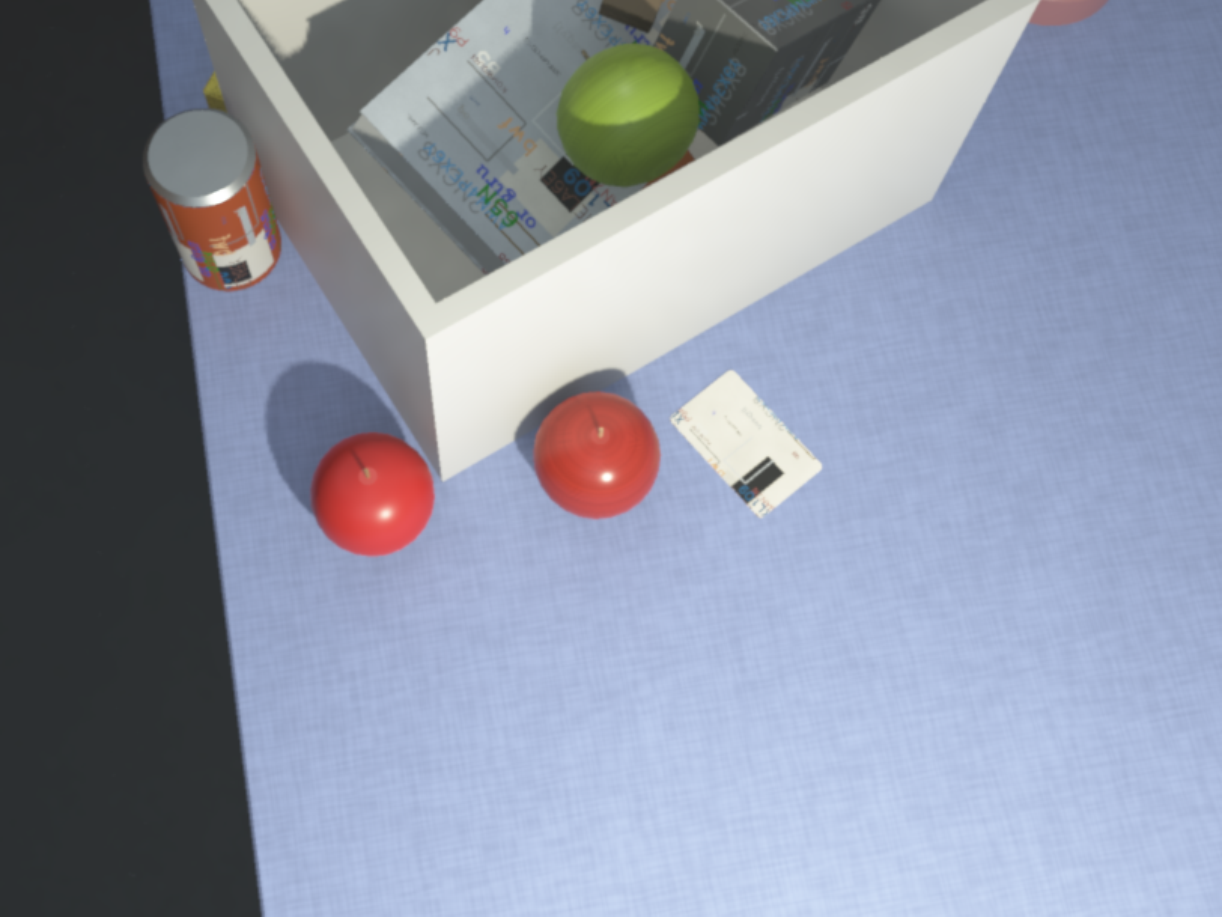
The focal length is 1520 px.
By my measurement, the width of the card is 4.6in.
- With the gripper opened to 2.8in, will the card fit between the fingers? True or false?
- False.
